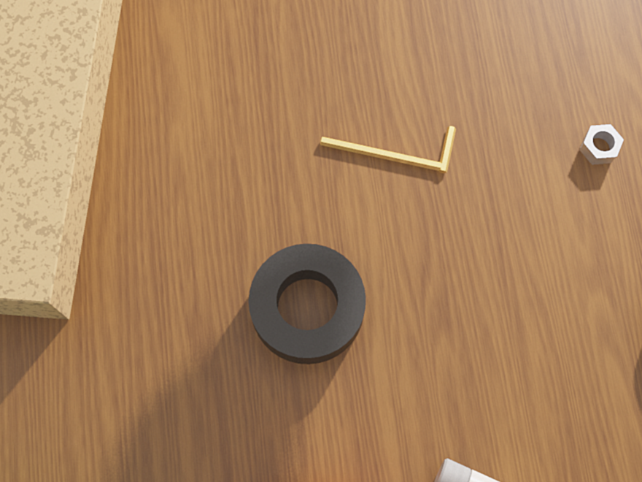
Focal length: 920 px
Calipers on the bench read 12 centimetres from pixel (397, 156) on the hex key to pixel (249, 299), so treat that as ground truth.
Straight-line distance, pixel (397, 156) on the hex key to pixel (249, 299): 12 centimetres.
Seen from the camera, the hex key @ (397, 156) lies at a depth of 52.4 centimetres.
